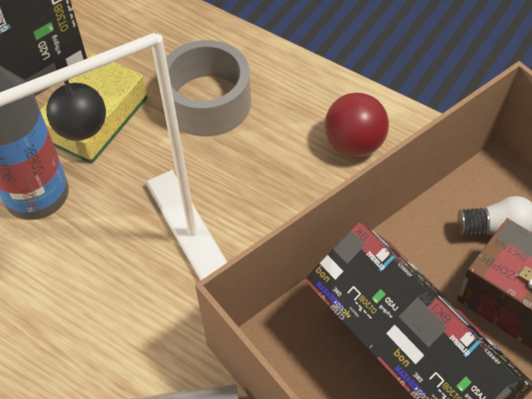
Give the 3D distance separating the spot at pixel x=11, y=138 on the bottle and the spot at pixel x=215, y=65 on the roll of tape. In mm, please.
271 millimeters.
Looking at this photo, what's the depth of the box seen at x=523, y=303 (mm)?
733 millimeters.
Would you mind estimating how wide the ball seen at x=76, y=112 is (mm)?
41 millimeters.
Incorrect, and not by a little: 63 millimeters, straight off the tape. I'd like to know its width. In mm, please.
63 millimeters.
